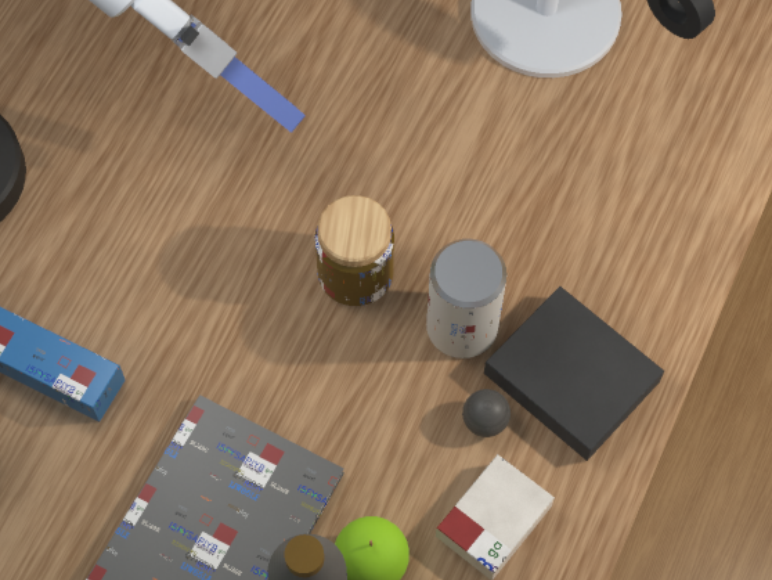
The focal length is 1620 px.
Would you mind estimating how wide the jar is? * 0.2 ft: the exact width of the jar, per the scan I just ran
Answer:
0.2 ft
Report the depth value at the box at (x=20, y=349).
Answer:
4.2 ft
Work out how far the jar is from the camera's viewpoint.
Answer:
4.2 ft
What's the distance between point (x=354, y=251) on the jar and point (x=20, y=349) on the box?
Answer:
0.9 ft
